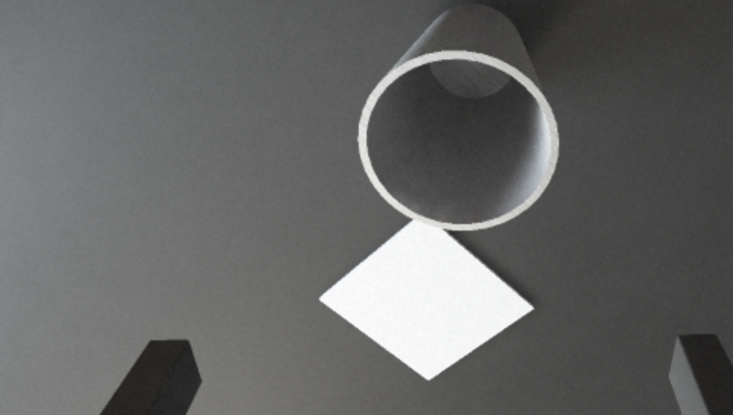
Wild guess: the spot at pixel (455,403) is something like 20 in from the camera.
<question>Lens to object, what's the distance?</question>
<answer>18.6 in</answer>
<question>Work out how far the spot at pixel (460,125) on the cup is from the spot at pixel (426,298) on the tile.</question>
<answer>5.8 in</answer>
